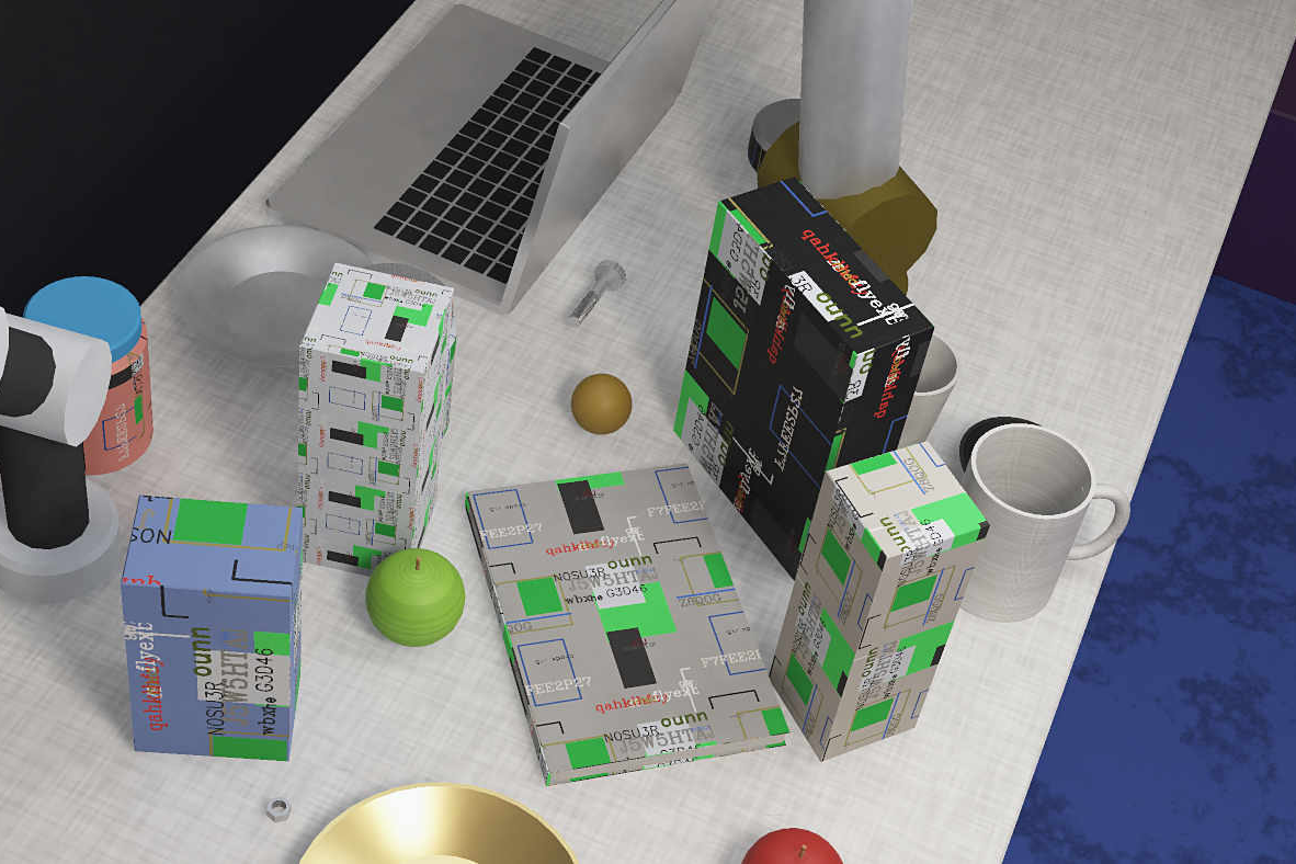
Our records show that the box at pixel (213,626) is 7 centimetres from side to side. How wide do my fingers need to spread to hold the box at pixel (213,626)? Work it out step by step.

Actual size: about 7.0 cm (from the question)
No estimate is needed, so the answer is 7.0 cm.
